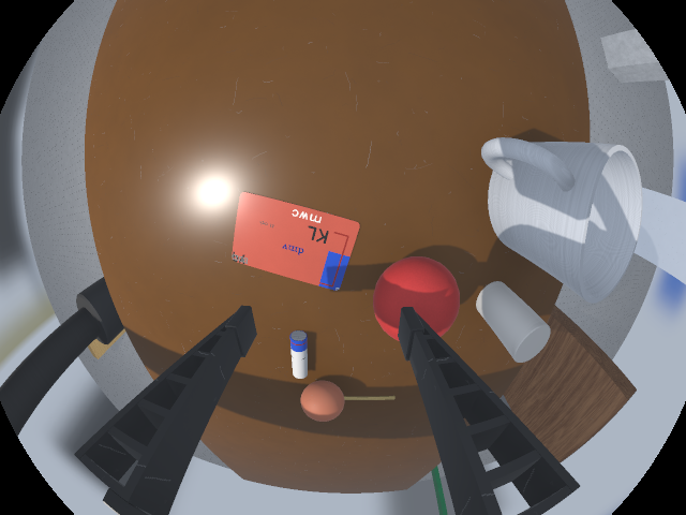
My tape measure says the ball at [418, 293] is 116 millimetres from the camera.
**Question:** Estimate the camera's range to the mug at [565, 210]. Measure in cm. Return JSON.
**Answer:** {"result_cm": 7.2}

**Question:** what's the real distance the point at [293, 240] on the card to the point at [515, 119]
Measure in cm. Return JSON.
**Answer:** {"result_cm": 19.3}

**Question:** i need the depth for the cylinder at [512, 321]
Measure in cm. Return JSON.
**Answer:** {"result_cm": 12.6}

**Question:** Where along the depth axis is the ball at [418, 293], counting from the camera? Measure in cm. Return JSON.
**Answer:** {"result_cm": 11.6}

